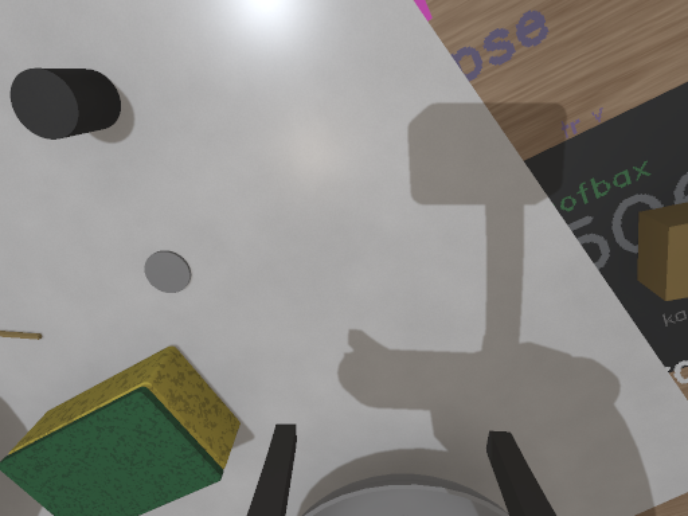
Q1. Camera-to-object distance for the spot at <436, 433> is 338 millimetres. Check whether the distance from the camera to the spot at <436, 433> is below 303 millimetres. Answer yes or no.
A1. No

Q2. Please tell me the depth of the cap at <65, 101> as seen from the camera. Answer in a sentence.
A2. Along the camera's viewing axis, the cap at <65, 101> is 212 millimetres out.

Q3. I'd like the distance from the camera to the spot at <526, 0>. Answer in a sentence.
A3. In camera coordinates, the spot at <526, 0> has a depth of 225 millimetres.

